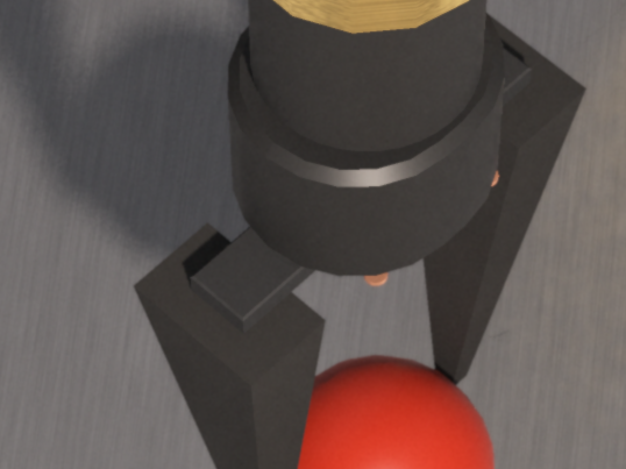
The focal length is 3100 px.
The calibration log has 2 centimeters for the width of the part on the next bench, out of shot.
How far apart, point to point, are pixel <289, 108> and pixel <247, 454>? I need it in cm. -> approx. 10.6 cm
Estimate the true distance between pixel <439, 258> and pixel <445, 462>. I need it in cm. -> approx. 5 cm
